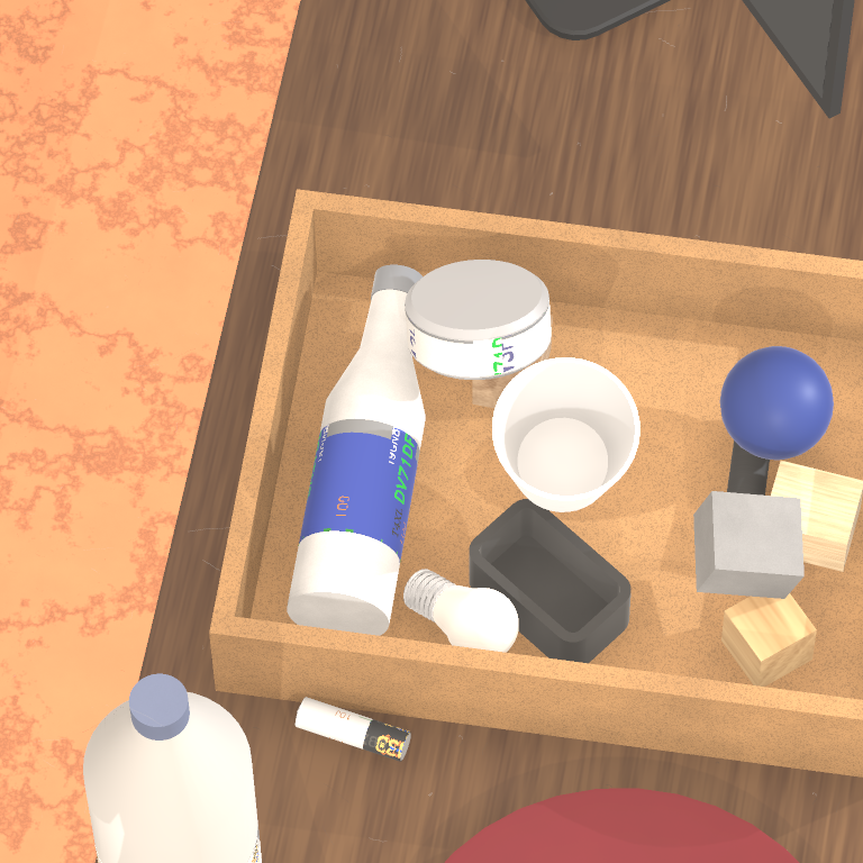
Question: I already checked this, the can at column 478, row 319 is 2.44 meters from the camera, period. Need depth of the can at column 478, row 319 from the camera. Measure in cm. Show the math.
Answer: Depth ~ 244.0 cm (your figure)
There's nothing to calculate: the depth is 244.0 cm.
